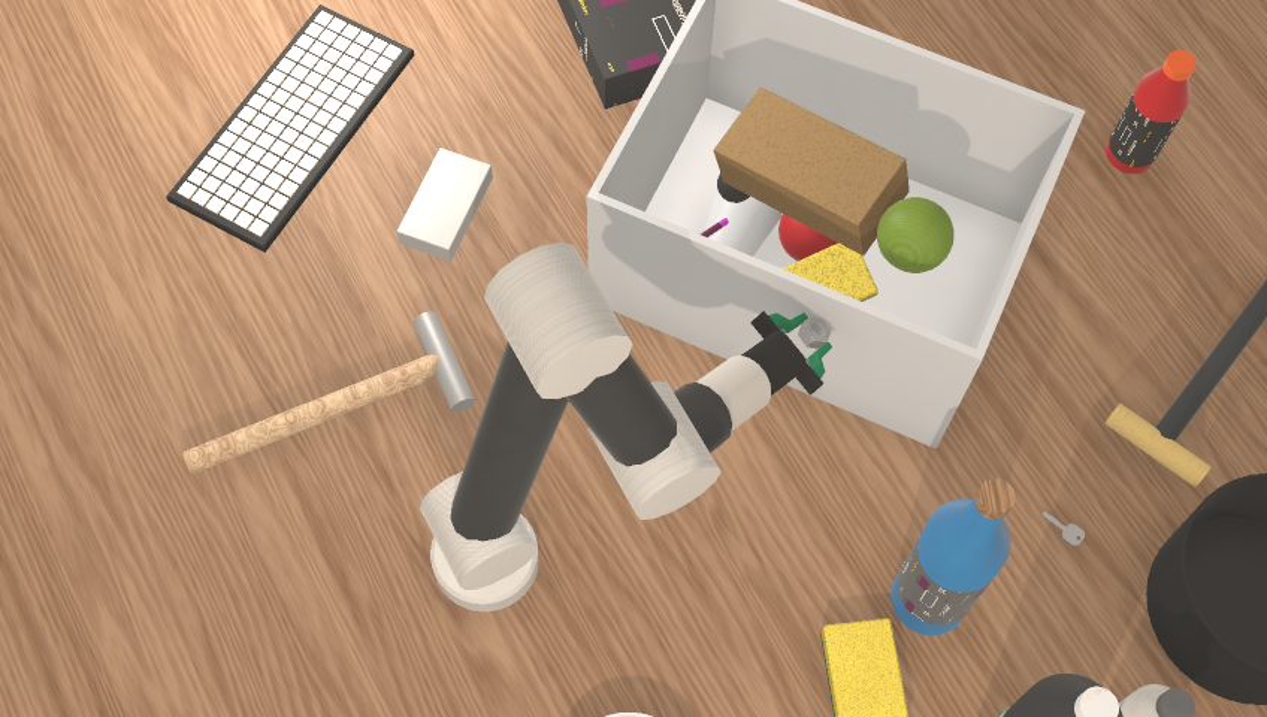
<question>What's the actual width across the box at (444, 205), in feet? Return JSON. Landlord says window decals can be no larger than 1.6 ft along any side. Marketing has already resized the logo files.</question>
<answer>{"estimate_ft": 0.2}</answer>
